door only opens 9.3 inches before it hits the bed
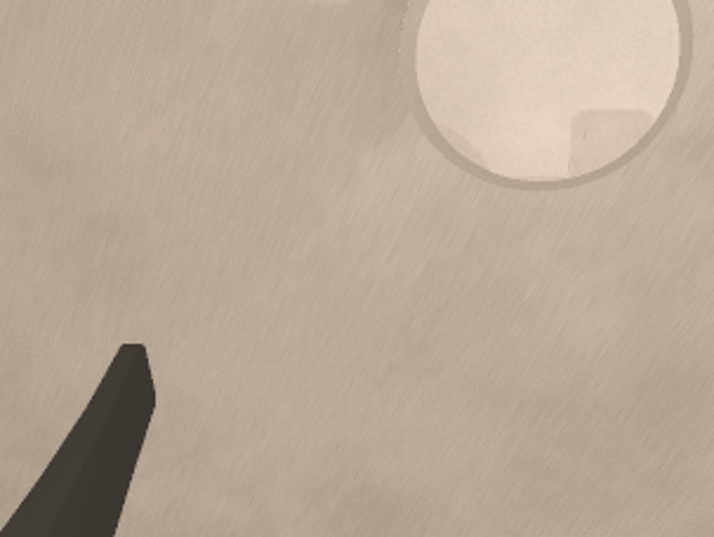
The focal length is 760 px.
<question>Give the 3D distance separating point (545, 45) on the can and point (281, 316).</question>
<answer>8.2 inches</answer>
